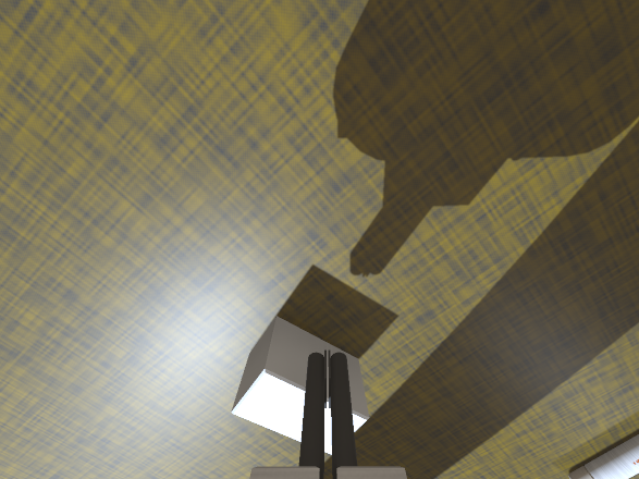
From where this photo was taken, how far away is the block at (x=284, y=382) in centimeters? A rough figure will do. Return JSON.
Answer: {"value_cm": 12}
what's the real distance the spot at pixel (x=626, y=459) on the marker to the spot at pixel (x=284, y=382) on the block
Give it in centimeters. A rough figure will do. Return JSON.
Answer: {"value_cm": 26}
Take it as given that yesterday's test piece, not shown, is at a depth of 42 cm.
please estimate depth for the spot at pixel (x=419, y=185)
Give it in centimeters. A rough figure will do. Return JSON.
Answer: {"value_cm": 13}
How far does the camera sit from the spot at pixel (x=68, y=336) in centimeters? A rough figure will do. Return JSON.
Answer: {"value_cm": 16}
